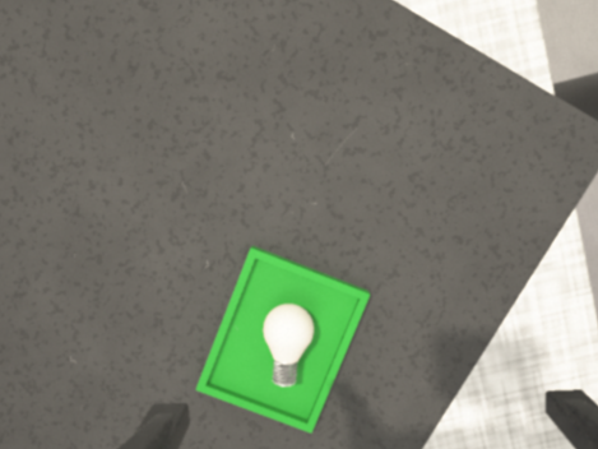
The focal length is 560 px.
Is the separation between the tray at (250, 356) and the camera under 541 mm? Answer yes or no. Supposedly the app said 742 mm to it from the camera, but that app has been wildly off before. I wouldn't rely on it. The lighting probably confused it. Yes.
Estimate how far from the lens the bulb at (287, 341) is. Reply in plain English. In camera coordinates, the bulb at (287, 341) has a depth of 364 mm.
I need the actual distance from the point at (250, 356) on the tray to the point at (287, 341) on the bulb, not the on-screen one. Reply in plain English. From the point at (250, 356) on the tray to the point at (287, 341) on the bulb it is 50 mm.
